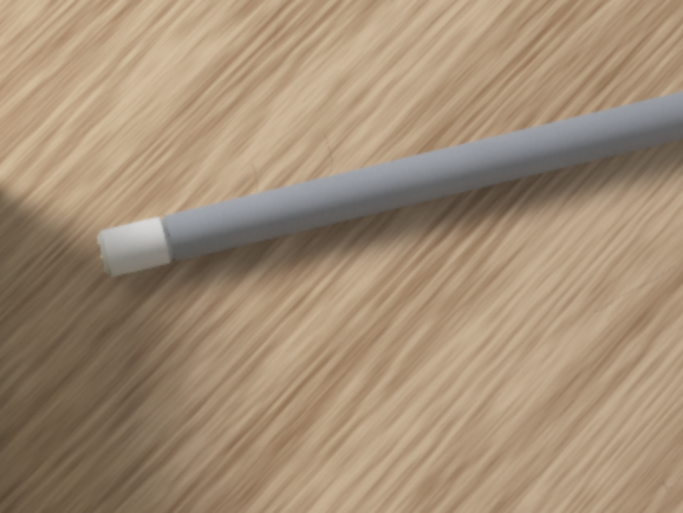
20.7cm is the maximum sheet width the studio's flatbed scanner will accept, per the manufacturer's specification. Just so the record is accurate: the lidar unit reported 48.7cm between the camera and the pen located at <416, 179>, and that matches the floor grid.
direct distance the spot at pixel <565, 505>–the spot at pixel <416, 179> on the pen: 5.8cm
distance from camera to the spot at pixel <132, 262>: 48.3cm
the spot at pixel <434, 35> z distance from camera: 50.6cm
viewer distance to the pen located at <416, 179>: 48.7cm
